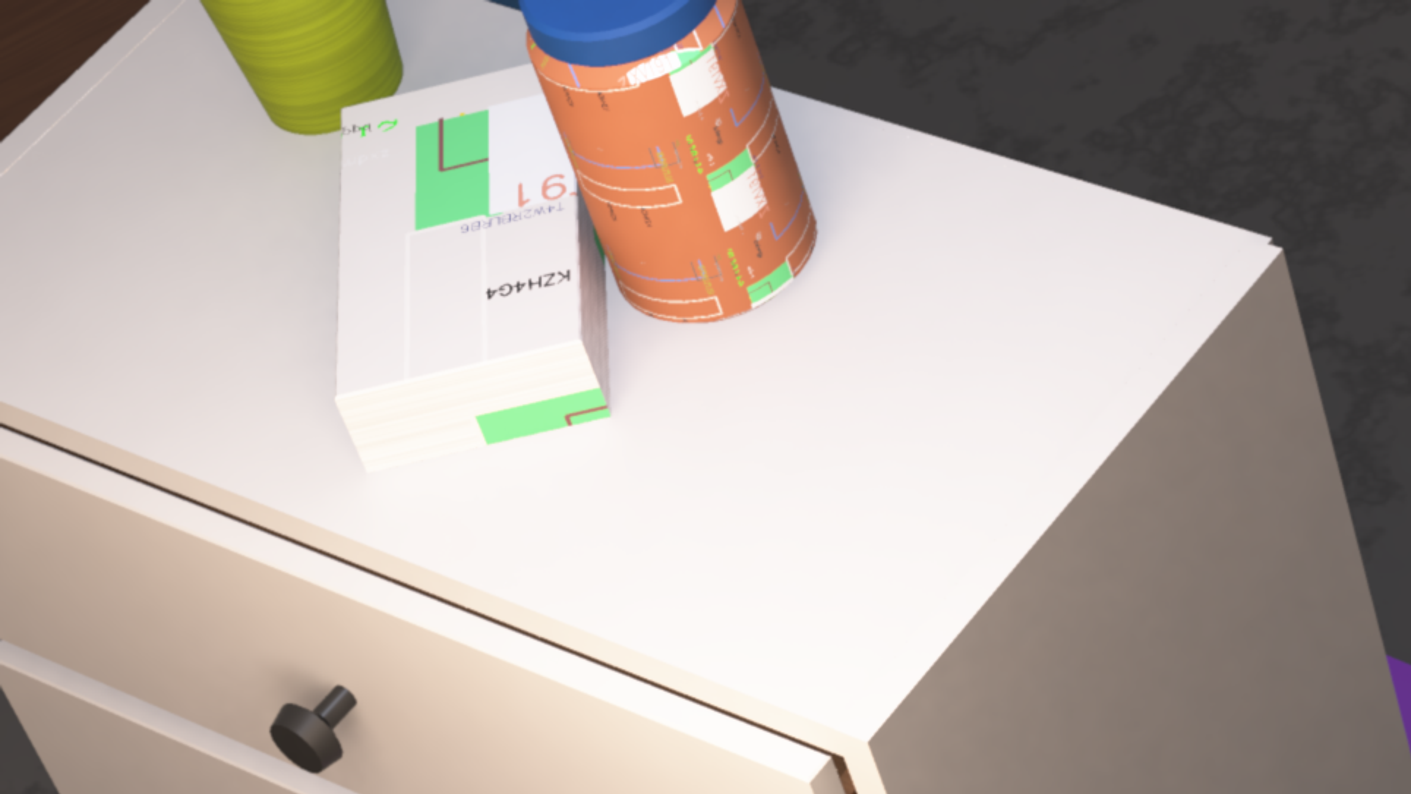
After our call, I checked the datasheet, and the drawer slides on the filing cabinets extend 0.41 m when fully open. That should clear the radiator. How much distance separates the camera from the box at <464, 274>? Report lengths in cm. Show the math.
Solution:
Physical span ≈ 9.3 cm
Edge pixels: (336, 294), (596, 234)
Span in the image = sqrt((596 - 336)^2 + (294 - 234)^2) = 267 px
Focal length ≈ 4890 px
Depth = focal length * physical span / span in the image = 4890 * 9.3 / 267 = 170.3 cm
